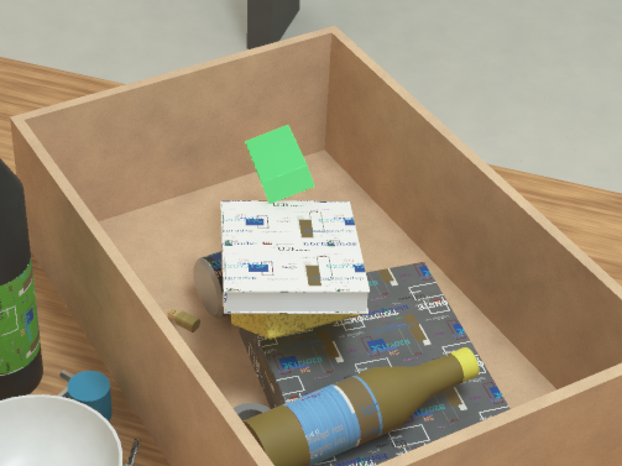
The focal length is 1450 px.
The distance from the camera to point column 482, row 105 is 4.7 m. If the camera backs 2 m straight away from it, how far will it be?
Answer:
That would be 6.7 m.
